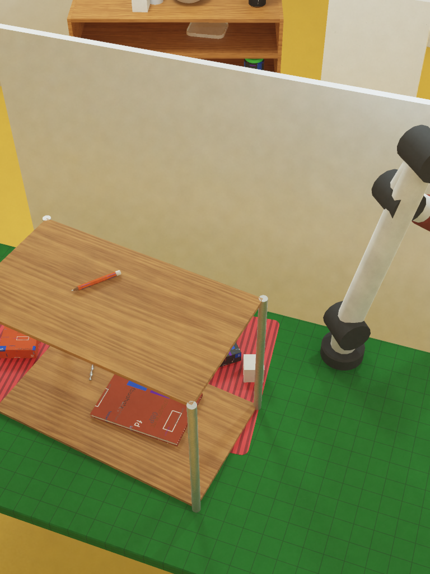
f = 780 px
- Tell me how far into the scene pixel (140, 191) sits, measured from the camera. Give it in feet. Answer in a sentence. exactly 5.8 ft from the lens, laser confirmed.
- Pixel (140, 191) is at a depth of 5.8 ft.
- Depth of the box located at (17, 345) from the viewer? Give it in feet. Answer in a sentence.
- In camera coordinates, the box located at (17, 345) has a depth of 4.6 ft.
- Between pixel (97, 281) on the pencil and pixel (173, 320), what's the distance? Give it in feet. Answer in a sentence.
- Going straight from pixel (97, 281) on the pencil to pixel (173, 320) covers 0.5 ft.
